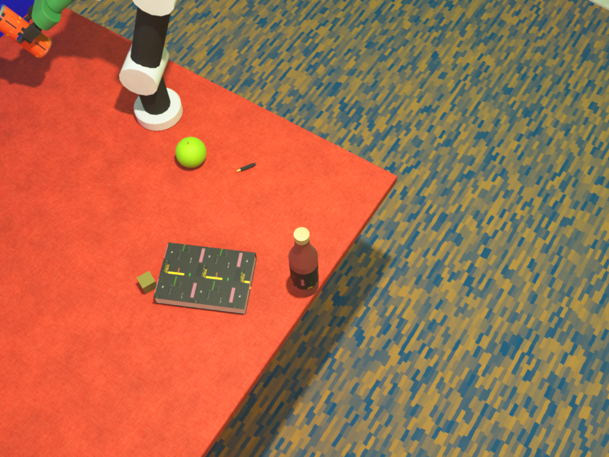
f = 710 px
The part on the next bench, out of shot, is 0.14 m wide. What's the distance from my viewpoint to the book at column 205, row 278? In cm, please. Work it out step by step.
True size ≈ 14.0 cm
Edge pixels: (201, 309), (208, 247)
Size in pixels = √((208 - 201)² + (309 - 247)²) = 62 px
Distance = focal length × true size / size in pixels = 710 × 14.0 / 62 = 160.3 cm
